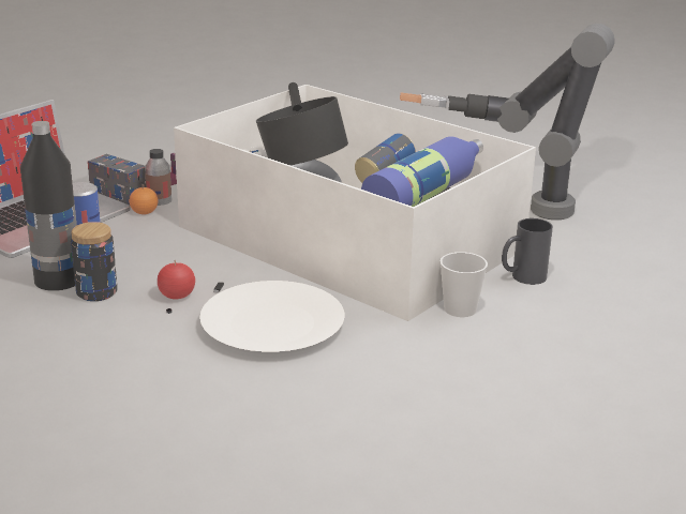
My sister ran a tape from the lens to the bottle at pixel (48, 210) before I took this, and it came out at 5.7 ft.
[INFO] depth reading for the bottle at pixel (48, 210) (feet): 5.7
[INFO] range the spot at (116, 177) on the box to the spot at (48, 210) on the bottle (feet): 1.3
